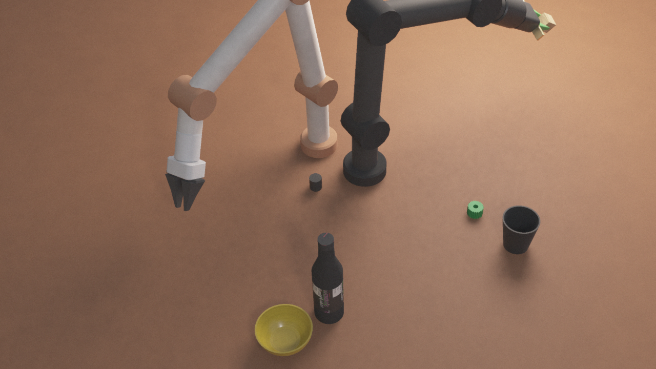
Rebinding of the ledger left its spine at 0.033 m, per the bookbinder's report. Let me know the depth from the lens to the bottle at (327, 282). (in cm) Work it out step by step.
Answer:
Physical span ≈ 5.8 cm
Edges: (312, 278), (343, 277)
Apparent span = √((343 - 312)² + (278 - 277)²) = 31 px
Focal length ≈ 800 px
Depth = focal length · physical span / apparent span = 800 · 5.8 / 31 = 149.7 cm
